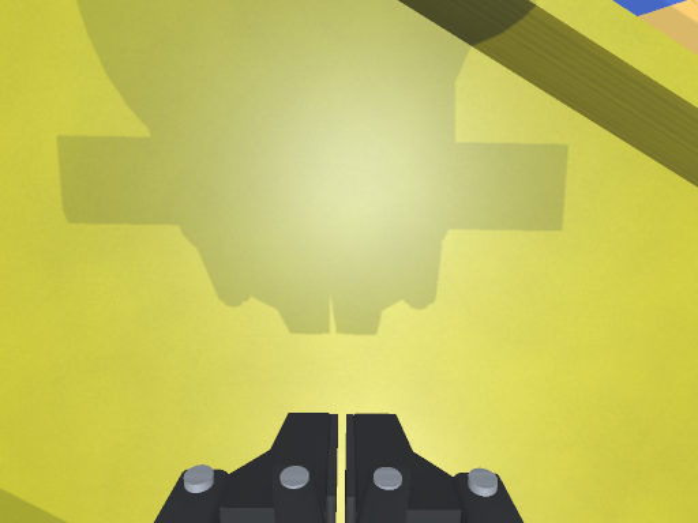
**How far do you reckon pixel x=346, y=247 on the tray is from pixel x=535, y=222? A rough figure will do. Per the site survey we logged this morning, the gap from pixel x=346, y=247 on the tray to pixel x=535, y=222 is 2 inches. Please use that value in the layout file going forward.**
Straight line: 2 inches.

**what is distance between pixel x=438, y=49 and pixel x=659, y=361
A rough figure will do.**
Straight line: 4 inches.

